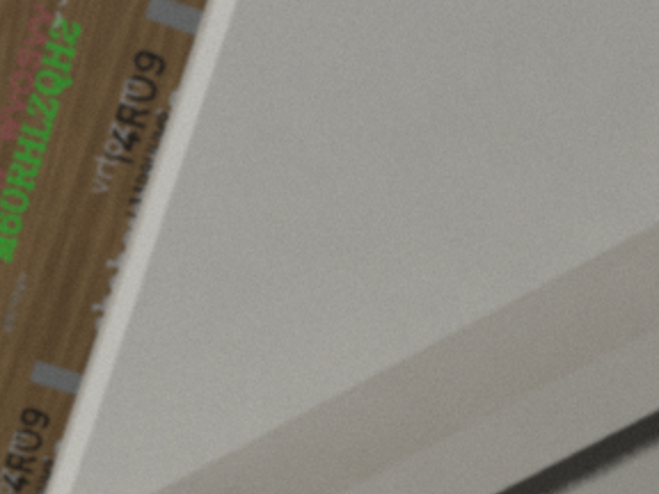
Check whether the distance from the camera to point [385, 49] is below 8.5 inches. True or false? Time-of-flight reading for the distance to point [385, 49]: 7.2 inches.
true
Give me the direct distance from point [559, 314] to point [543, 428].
0.8 inches
